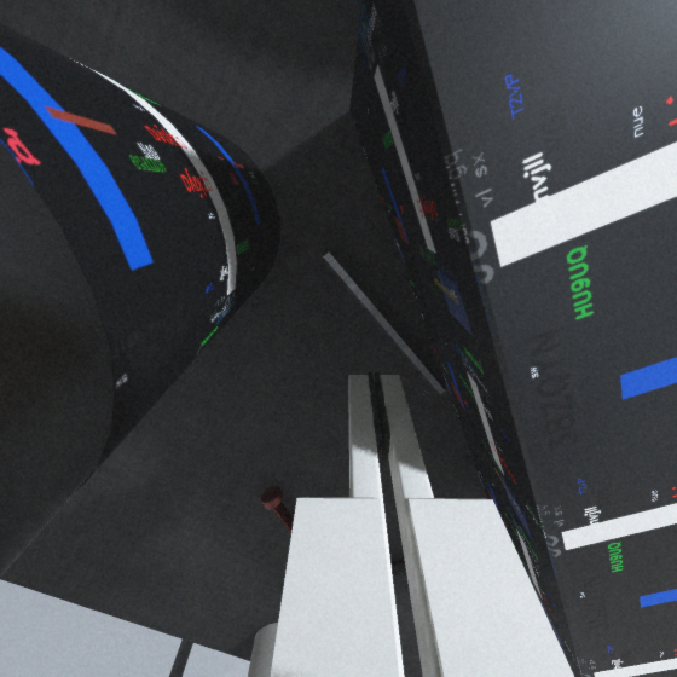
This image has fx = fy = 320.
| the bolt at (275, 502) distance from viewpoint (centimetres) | 17 |
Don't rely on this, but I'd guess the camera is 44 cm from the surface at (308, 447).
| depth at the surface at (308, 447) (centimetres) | 17 |
